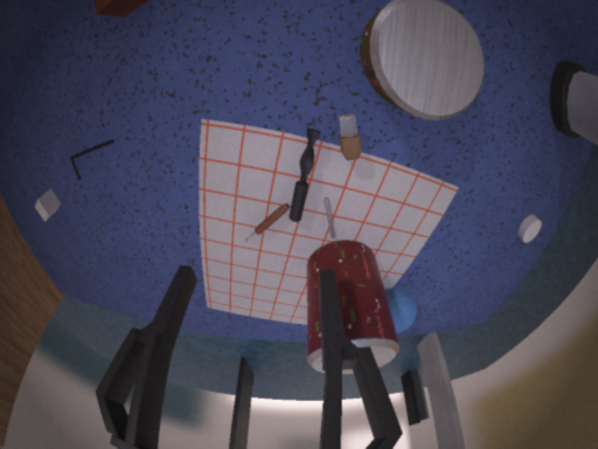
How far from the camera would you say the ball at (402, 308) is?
22.8 centimetres
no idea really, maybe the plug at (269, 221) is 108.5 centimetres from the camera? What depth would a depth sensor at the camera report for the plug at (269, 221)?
20.2 centimetres
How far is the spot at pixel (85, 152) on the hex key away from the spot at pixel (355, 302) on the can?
29.3 centimetres
